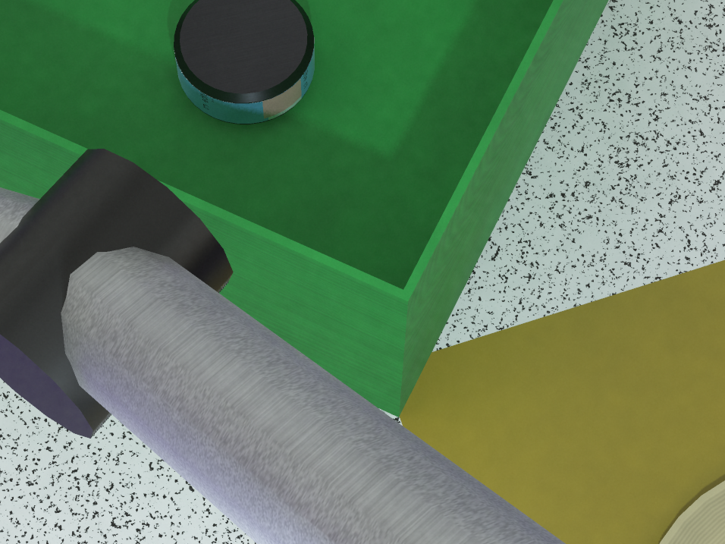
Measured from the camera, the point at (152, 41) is 45.9 in away.
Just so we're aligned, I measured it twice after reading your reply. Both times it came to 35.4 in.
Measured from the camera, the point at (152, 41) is 35.4 in away.
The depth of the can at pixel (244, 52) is 34.1 in.
